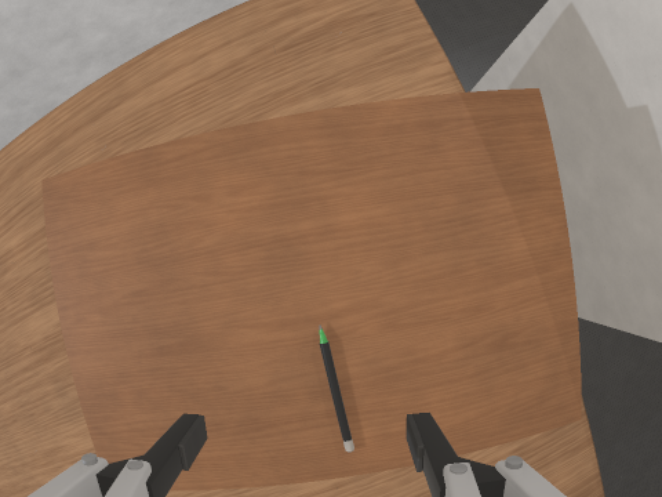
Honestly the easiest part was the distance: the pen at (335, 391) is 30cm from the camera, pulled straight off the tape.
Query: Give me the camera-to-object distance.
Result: The camera is 30cm from the pen at (335, 391).
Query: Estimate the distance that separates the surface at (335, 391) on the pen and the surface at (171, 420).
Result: Straight line: 14cm.
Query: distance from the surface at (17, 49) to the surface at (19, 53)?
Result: I get 1.1cm.
